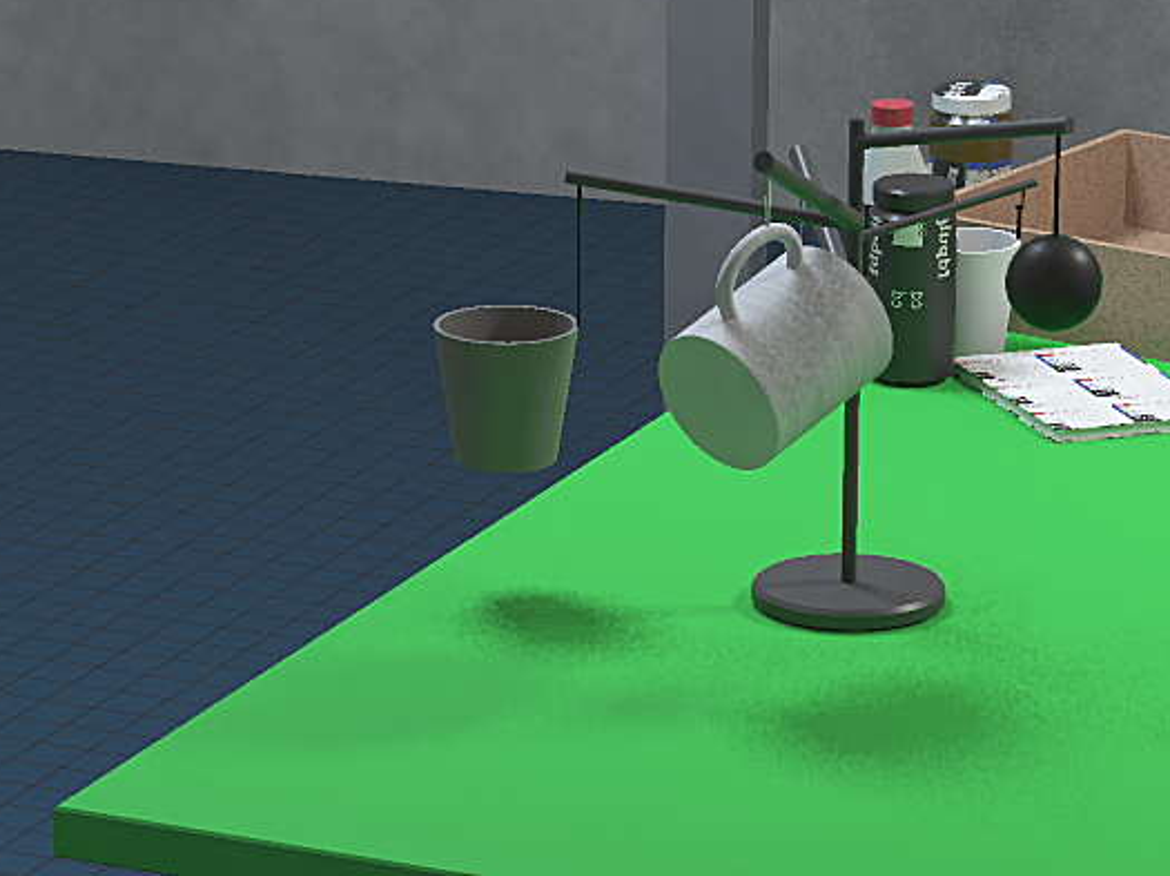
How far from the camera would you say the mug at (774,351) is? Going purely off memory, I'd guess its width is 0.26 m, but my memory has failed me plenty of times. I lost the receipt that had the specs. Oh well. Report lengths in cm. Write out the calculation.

Actual size ~ 9.4 cm
Edges: (716, 297), (830, 411)
Size in the image = sqrt((830 - 716)**2 + (411 - 297)**2) = 161 px
Focal length ~ 6210 px
Distance = focal length * actual size / size in the image = 6210 * 9.4 / 161 = 362.6 cm
